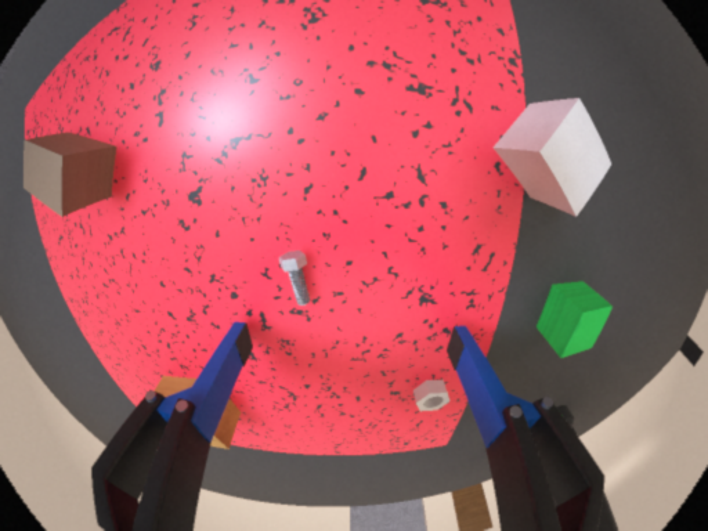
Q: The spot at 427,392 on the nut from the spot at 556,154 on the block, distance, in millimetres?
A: 130 millimeters
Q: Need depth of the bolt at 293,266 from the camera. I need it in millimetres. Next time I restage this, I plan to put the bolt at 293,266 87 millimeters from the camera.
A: 91 millimeters
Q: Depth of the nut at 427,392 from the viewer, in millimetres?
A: 127 millimeters
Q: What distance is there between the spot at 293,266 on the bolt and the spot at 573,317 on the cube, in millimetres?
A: 132 millimeters
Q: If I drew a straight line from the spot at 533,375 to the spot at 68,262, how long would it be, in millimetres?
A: 358 millimeters
